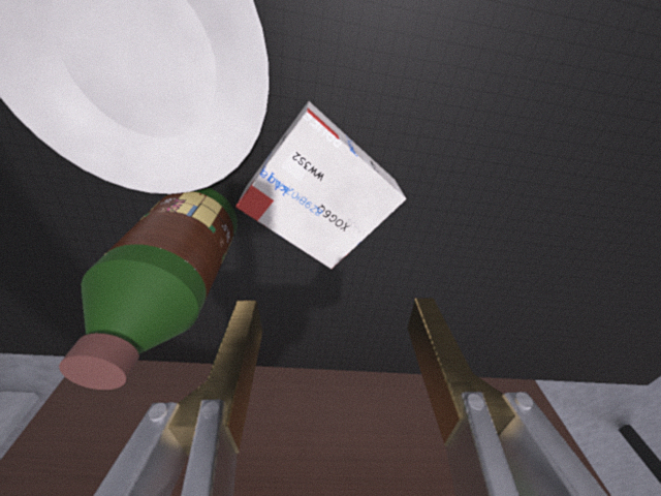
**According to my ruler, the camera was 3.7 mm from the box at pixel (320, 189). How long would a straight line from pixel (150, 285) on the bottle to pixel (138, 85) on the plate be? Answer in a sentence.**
That's roughly 153 mm.

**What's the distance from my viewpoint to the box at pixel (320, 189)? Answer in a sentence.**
That 3.7 mm doesn't fit this picture. I'd estimate 220 mm.

